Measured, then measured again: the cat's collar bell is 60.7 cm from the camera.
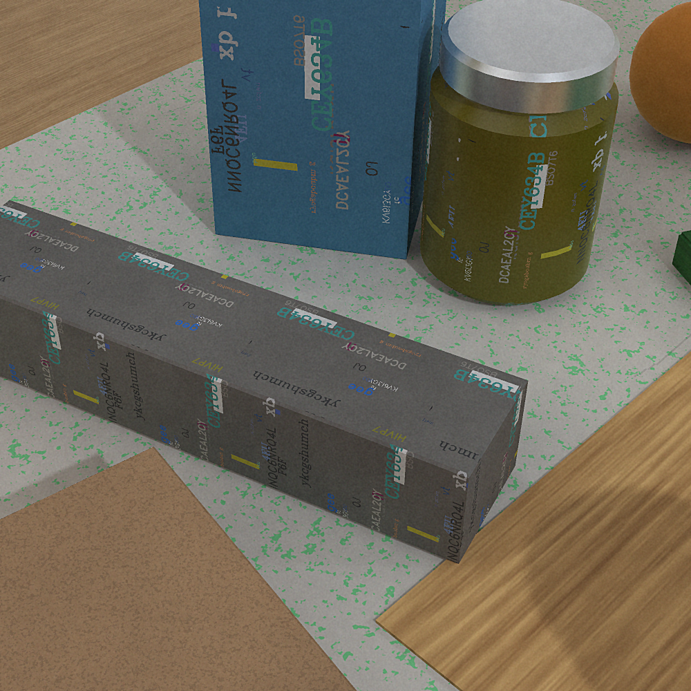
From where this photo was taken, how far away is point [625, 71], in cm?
57.2
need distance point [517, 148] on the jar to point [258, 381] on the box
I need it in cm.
11.5
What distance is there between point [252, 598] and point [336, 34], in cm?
19.7
